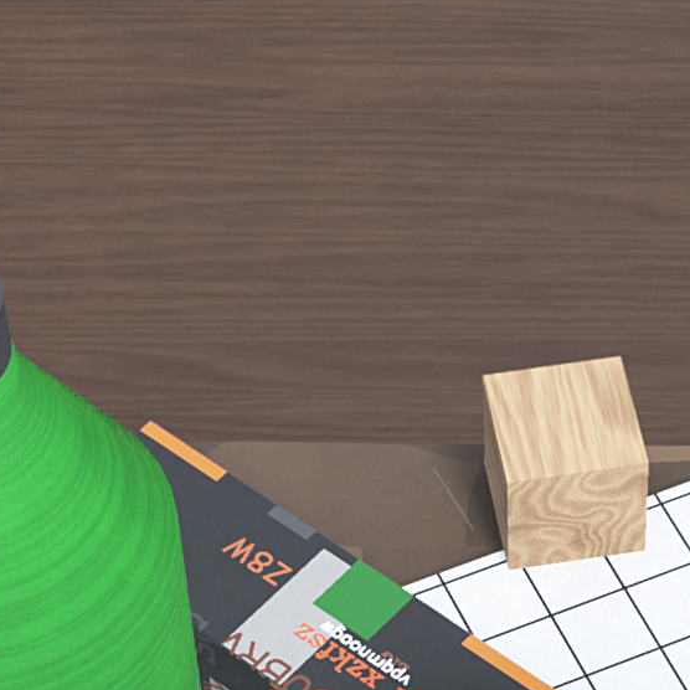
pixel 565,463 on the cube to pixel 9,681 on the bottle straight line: 31 centimetres
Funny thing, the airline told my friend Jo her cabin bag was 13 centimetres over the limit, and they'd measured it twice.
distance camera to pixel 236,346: 224 centimetres
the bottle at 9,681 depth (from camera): 72 centimetres
